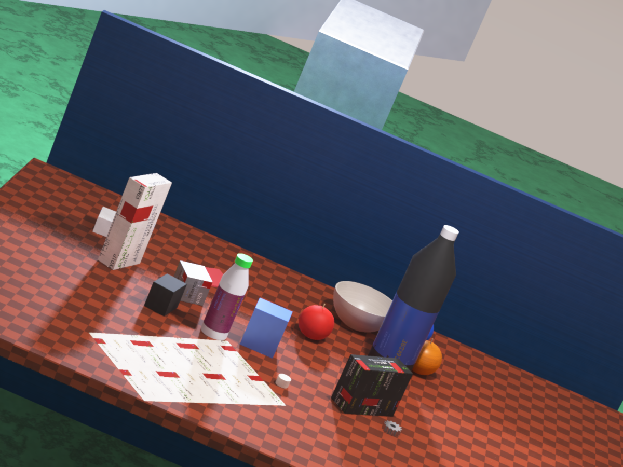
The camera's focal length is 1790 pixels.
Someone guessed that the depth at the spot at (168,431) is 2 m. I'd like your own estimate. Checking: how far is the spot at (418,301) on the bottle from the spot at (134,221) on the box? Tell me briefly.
Roughly 0.55 m in a straight line.
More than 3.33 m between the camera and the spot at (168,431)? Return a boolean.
true
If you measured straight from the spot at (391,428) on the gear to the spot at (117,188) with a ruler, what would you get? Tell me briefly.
About 1.06 m.
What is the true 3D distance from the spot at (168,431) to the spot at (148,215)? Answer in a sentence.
That's roughly 0.9 m.
